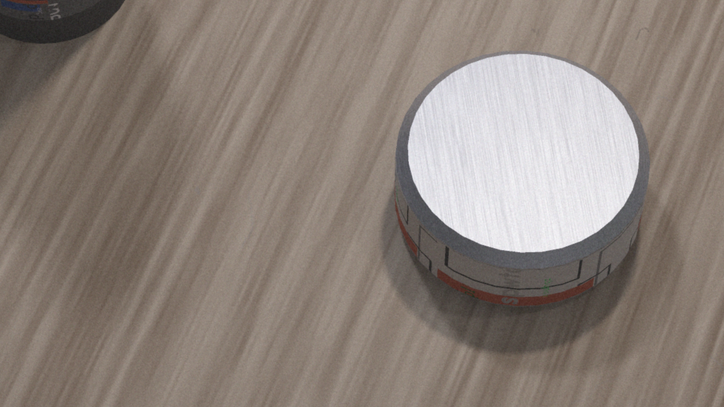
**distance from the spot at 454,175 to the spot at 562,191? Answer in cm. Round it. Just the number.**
4

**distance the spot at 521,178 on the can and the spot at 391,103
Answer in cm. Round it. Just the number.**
7

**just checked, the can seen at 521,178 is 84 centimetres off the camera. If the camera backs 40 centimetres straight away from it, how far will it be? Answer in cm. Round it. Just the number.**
124

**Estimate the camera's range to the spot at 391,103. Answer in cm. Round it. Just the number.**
90

